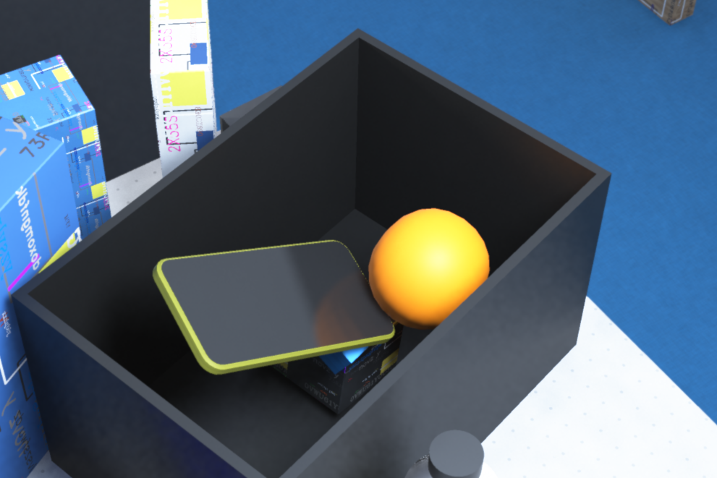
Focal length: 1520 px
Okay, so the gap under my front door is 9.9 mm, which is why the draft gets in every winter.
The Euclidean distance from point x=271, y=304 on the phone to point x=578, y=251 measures 198 mm.
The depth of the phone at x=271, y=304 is 883 mm.
